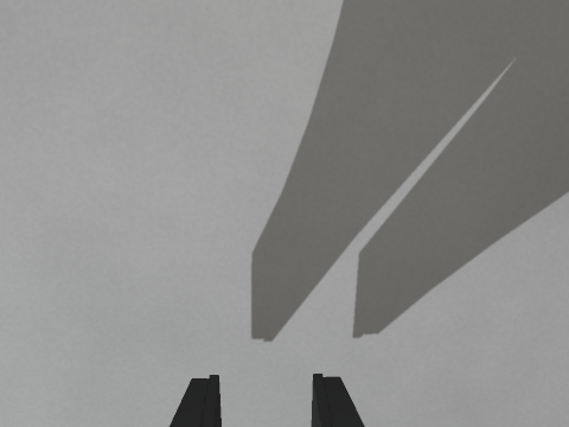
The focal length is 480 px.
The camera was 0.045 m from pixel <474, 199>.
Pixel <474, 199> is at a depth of 0.045 m.
